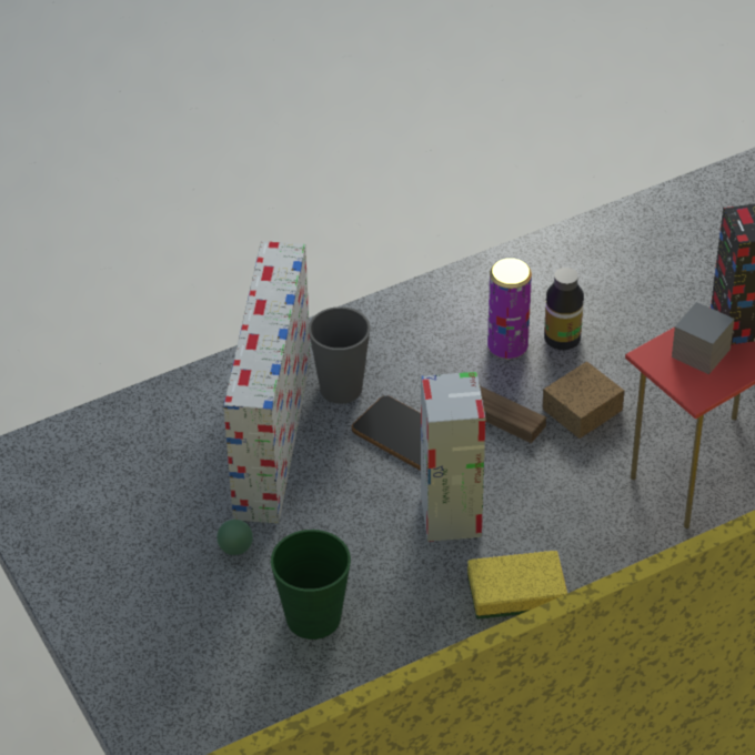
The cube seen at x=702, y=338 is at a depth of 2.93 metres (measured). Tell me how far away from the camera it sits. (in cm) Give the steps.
Distance: about 293.0 cm (your figure)
So the depth is 293.0 cm.
